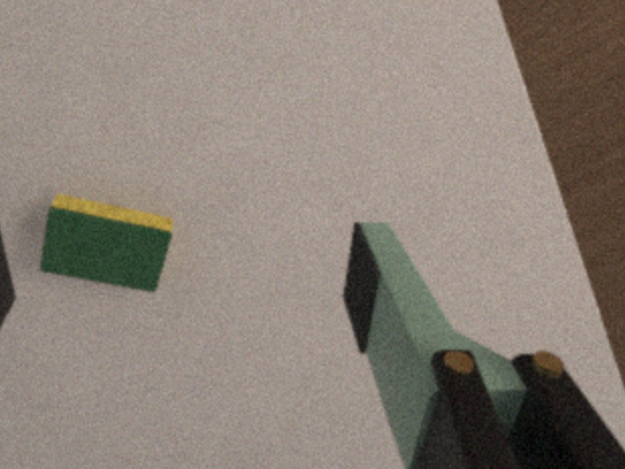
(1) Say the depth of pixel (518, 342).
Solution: 55.7 centimetres.
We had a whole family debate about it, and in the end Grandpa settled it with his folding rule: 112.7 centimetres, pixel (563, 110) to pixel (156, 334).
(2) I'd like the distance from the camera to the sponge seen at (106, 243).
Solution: 38.1 centimetres.
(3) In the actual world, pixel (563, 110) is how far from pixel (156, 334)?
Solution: 112.7 centimetres.
